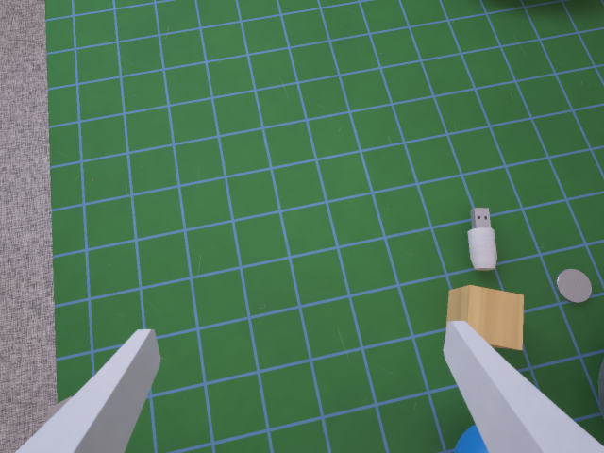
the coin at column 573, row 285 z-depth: 196 mm
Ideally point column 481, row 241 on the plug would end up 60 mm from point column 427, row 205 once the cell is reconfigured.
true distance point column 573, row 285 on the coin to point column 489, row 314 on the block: 66 mm
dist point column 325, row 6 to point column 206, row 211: 164 mm
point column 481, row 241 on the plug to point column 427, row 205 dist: 35 mm
